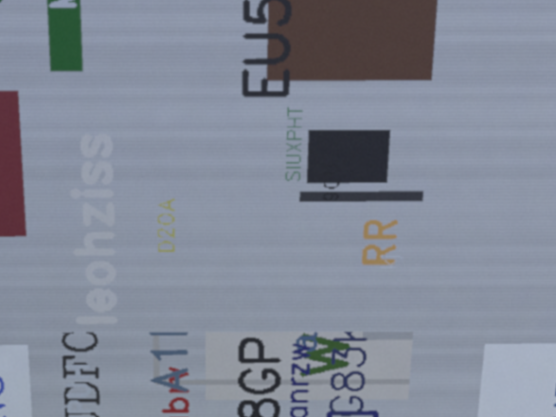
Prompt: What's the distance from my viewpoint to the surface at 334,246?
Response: Around 0.125 meters.

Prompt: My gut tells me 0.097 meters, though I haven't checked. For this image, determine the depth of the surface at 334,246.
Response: Around 0.125 meters.

